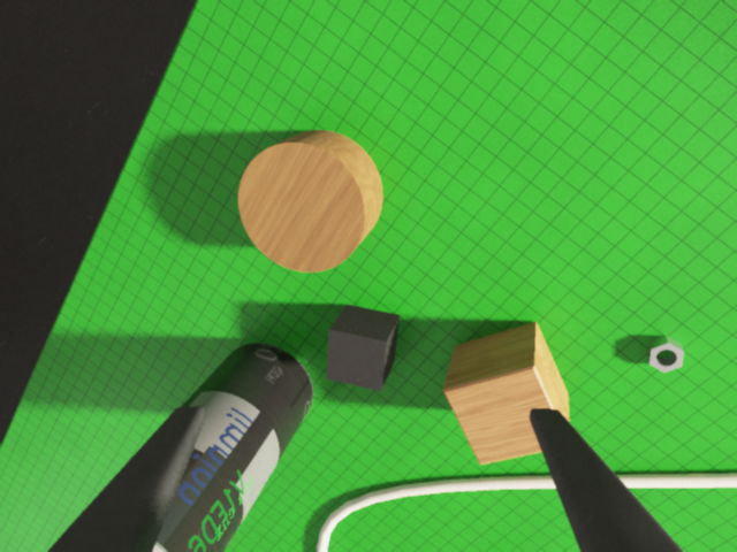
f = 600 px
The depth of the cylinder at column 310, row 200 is 9.8 in.
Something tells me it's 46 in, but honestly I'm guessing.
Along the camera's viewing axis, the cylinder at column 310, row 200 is 9.8 in out.
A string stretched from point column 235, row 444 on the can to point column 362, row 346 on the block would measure 2.7 in.
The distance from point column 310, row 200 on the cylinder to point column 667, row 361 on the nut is 6.7 in.
